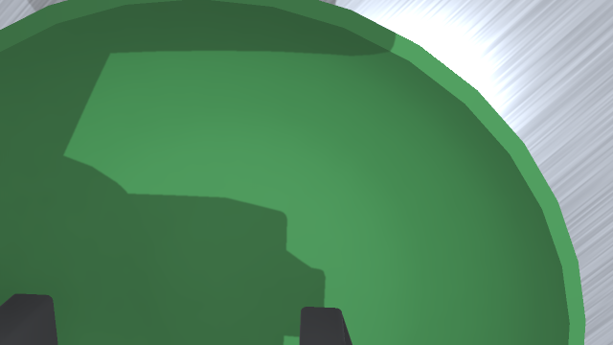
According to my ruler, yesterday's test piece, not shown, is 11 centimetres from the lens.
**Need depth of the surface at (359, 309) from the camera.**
around 13.1 centimetres

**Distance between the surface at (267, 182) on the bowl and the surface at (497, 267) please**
around 5.8 centimetres

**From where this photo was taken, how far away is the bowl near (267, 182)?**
around 12.2 centimetres

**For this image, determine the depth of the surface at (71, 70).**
around 9.4 centimetres

